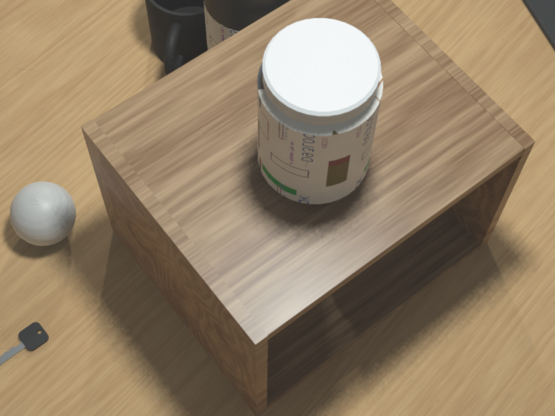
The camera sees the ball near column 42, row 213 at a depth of 33.7 inches.
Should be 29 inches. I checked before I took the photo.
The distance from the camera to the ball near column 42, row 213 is 29 inches.
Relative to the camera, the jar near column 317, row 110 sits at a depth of 20.9 inches.
